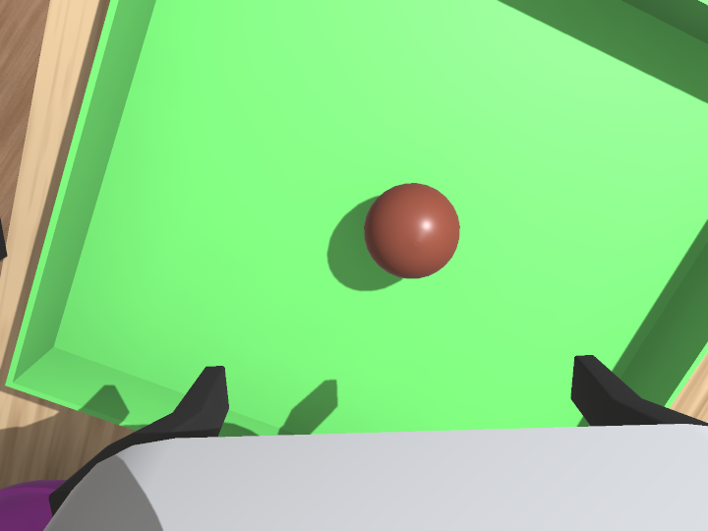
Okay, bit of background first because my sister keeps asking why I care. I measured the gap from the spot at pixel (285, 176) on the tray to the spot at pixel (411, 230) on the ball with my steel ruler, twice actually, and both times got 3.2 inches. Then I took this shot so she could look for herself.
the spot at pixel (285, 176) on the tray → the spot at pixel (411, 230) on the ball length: 3.2 inches
